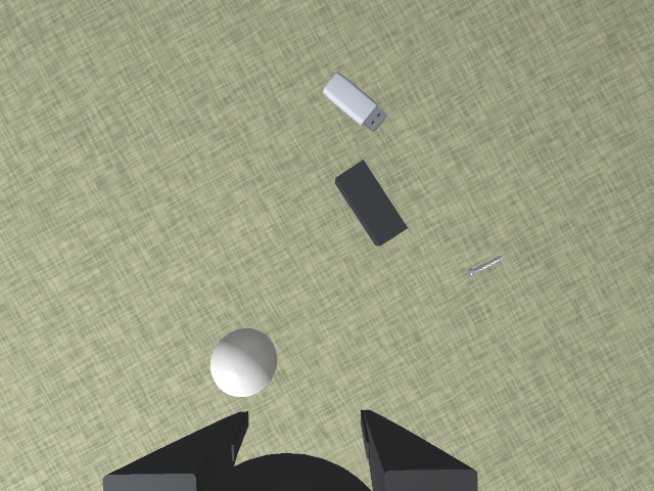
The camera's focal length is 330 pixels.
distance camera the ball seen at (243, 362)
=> roughly 0.184 meters
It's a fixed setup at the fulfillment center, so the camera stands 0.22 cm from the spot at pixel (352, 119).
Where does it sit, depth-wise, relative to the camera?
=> 0.22 cm can't be right. It looks like about 0.22 meters.
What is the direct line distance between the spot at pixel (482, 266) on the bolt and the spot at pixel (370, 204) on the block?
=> roughly 0.088 meters
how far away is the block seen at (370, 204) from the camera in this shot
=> roughly 0.2 meters
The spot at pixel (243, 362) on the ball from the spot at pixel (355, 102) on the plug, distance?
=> roughly 0.173 meters
